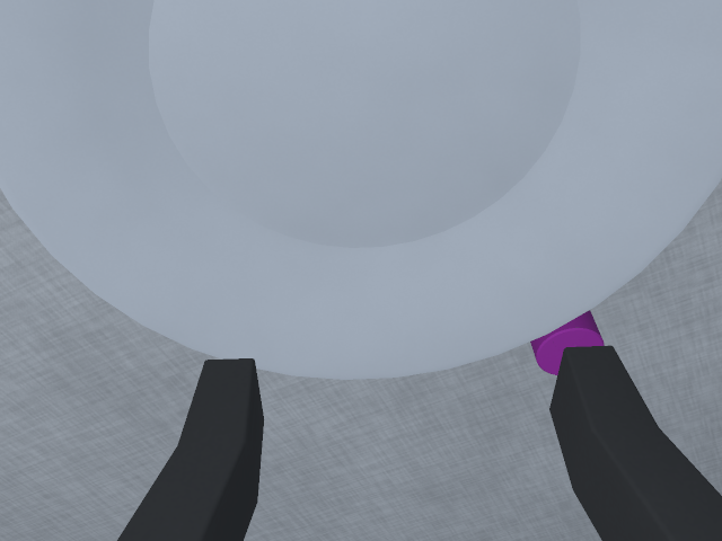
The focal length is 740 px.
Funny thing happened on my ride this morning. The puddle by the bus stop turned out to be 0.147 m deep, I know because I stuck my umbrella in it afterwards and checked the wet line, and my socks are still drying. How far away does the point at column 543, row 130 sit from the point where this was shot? 0.242 m.
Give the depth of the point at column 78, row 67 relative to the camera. 0.213 m.
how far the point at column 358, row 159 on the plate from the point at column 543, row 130 0.061 m.
